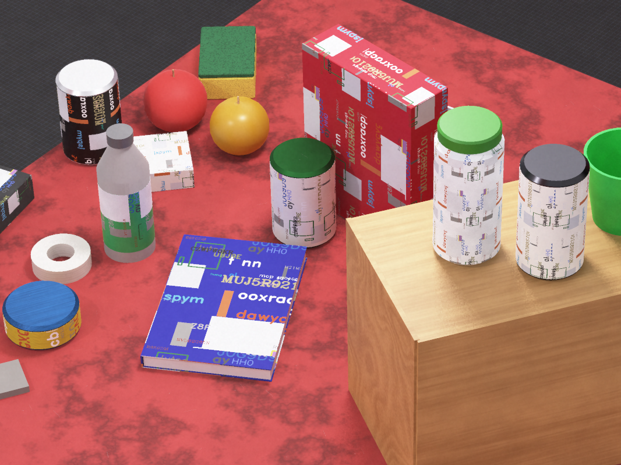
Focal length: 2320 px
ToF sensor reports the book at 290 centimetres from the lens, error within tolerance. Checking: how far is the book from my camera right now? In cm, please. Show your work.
Distance from the camera ~ 290.0 cm (from the question)
Answer: 290.0 cm
